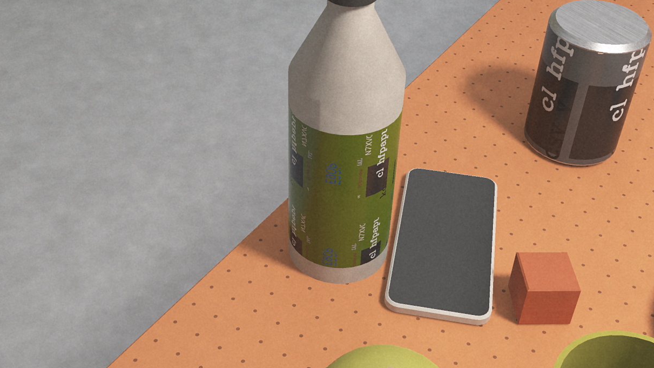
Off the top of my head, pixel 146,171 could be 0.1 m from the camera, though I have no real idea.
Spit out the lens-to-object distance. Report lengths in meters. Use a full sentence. In camera coordinates, pixel 146,171 has a depth of 1.883 m.
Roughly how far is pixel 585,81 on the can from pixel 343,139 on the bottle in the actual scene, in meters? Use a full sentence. The 3D distance between pixel 585,81 on the can and pixel 343,139 on the bottle comes to 0.223 m.
